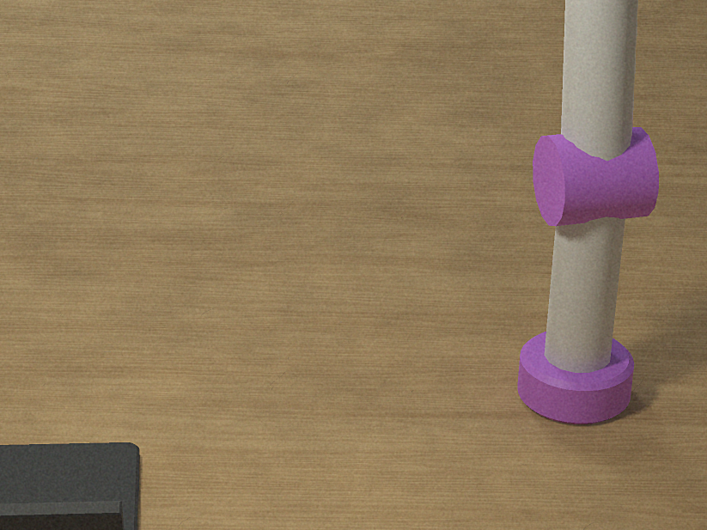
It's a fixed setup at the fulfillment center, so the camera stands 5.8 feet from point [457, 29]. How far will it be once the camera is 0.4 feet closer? 5.4 feet
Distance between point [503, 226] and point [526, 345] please Approximately 0.7 feet
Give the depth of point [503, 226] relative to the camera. Approximately 4.8 feet
